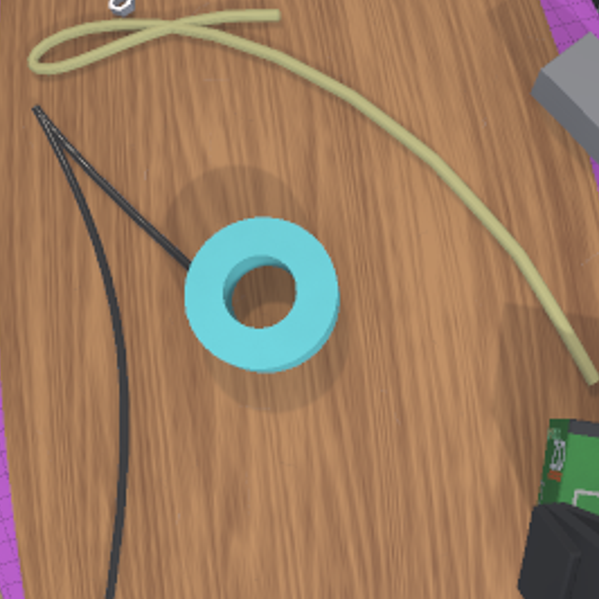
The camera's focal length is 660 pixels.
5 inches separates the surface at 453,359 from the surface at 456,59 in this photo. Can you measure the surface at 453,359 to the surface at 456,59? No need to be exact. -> 5 inches.
